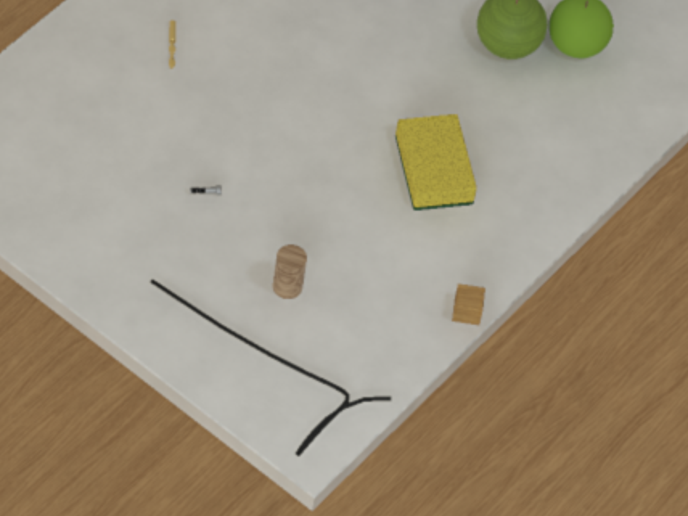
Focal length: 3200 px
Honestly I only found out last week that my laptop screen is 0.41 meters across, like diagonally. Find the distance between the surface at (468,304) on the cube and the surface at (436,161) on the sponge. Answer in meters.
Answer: 0.2 meters
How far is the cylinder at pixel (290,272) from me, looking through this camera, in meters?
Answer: 3.51 meters
